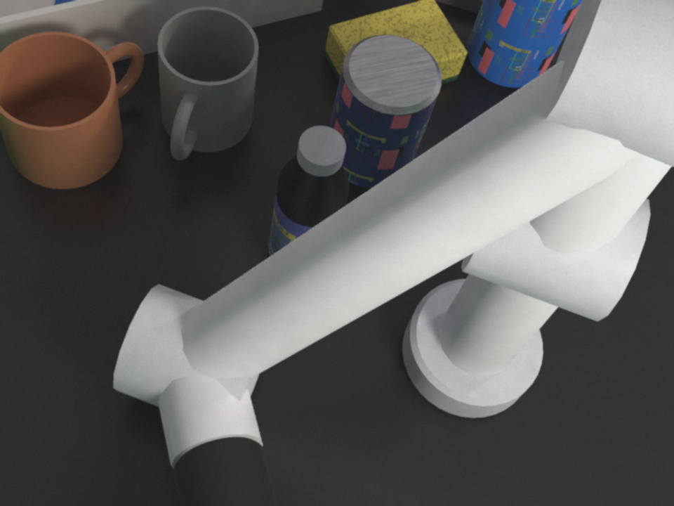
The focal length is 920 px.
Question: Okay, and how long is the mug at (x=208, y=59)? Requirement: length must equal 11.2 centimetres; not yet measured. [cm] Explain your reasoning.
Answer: Distance: about 72.6 cm
Edges: (205, 6), (213, 151)
Apparent span = sqrt((213 - 205)^2 + (151 - 6)^2) = 145 px
Real span = distance * apparent span / focal length = 72.6 * 145 / 920 = 11.4 cm
